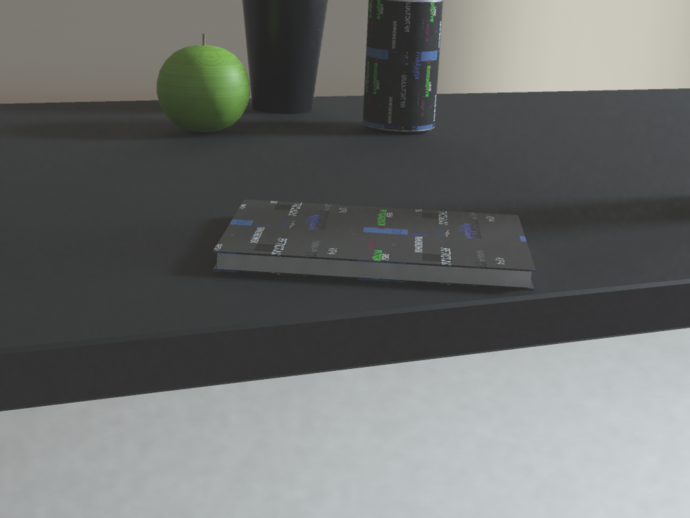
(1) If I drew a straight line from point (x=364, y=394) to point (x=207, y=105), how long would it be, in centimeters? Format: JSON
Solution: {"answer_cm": 181.6}
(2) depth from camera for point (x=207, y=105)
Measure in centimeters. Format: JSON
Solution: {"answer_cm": 97.5}
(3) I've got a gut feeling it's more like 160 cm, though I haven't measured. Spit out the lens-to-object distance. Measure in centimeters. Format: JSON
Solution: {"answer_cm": 97.5}
